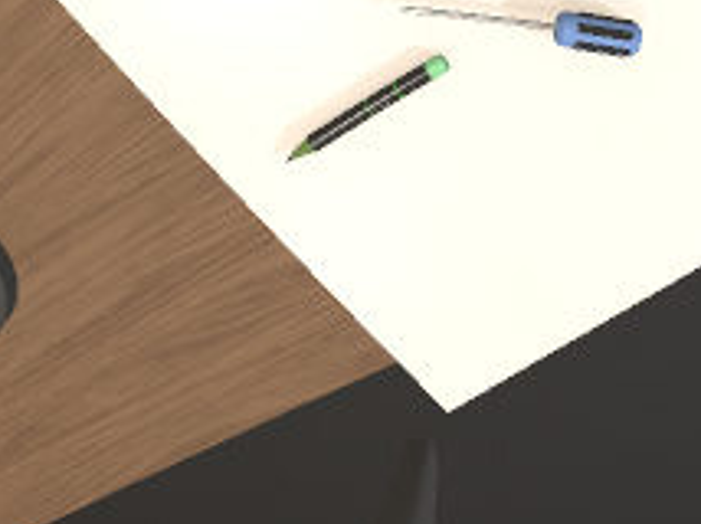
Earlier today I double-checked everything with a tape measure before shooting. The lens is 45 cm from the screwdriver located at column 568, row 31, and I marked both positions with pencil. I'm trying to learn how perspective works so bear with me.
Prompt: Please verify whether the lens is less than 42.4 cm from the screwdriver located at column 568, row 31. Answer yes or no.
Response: No.

